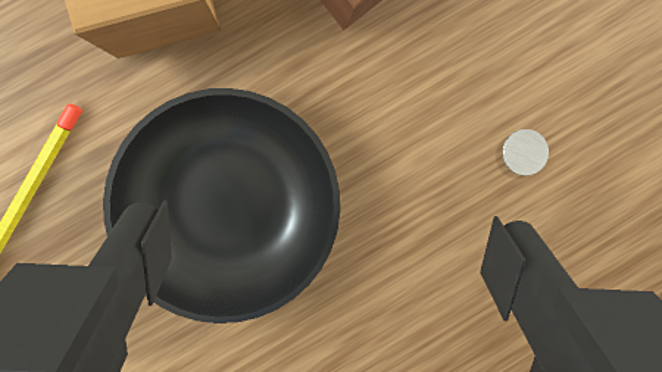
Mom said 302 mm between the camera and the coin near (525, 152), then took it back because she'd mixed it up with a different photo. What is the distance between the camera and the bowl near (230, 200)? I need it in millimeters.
235
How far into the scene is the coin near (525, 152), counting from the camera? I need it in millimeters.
250
